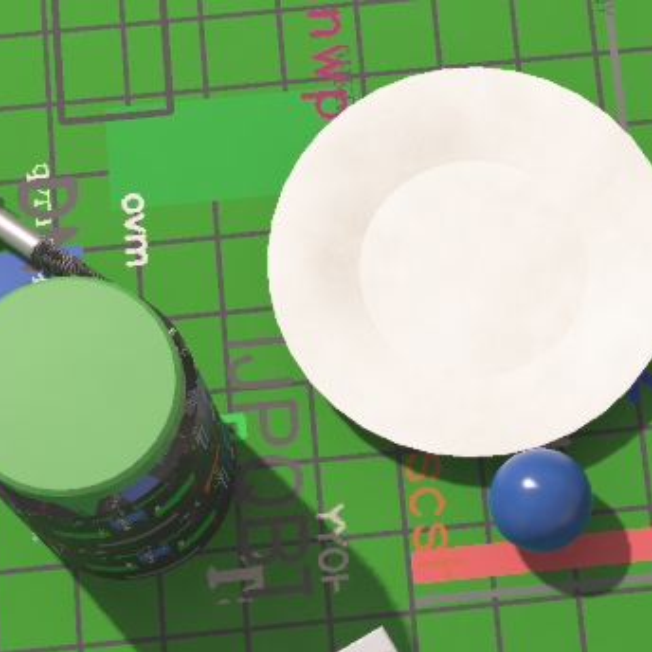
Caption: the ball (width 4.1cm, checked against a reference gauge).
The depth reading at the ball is 88.6cm.
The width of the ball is 4.1cm.
